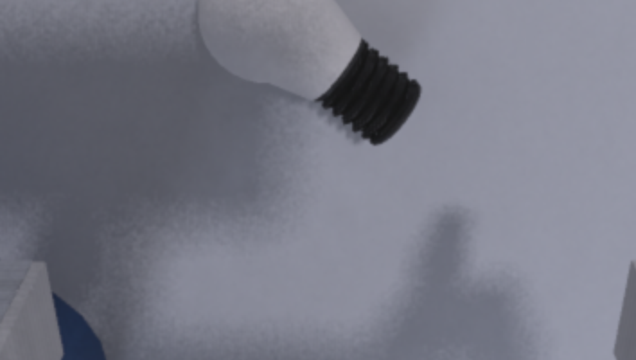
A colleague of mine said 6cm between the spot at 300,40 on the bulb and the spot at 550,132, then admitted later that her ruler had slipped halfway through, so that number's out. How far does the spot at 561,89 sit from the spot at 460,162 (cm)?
Roughly 2.8cm
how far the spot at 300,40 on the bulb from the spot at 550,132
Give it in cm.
Roughly 6.8cm
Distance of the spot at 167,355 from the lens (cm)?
Roughly 24.1cm
